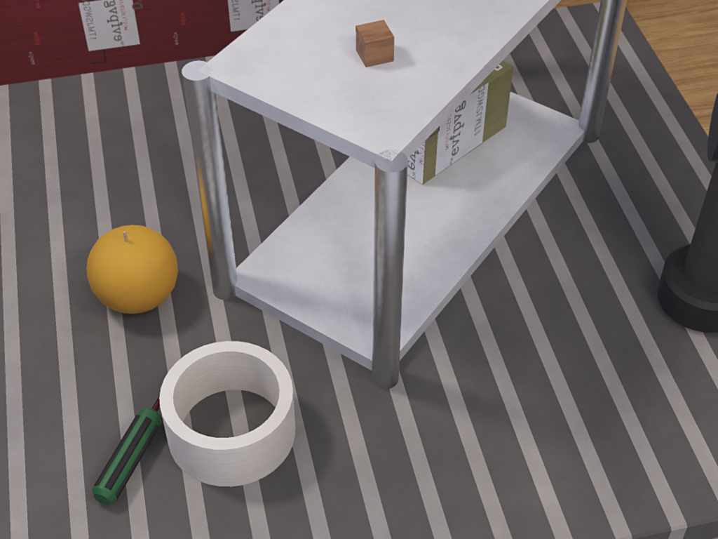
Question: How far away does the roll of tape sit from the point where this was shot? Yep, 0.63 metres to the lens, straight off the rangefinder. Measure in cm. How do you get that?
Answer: Depth = 63.0 cm (from the question)
No estimate is needed, so the answer is 63.0 cm.
